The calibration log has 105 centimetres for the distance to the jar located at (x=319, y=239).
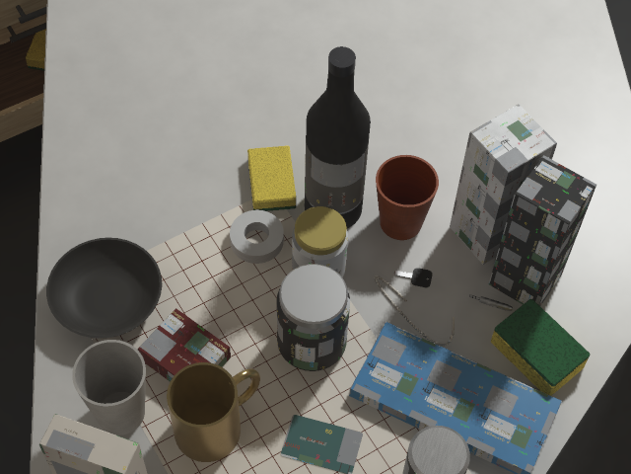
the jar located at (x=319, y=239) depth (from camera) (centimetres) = 105
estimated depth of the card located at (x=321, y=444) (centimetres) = 103
